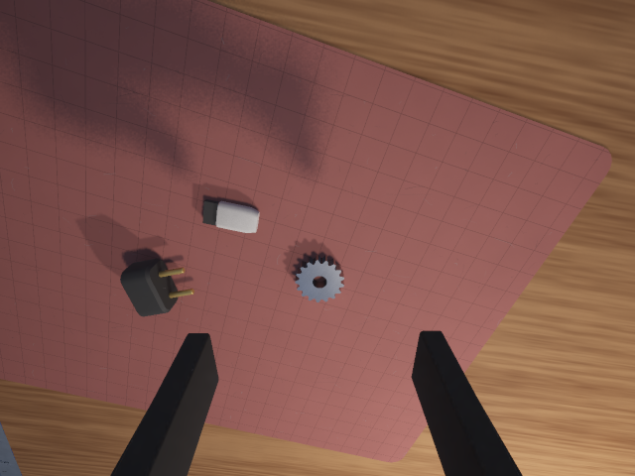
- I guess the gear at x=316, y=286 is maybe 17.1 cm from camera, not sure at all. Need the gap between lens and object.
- 23.1 cm
